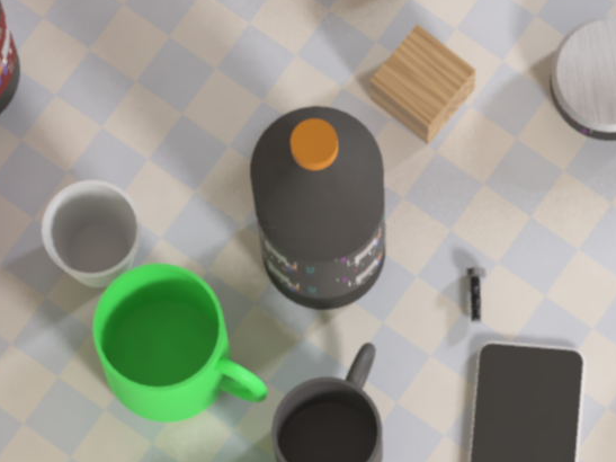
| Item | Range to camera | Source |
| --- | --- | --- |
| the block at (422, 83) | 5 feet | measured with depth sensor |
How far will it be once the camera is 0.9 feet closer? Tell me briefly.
That comes to 4.1 feet.

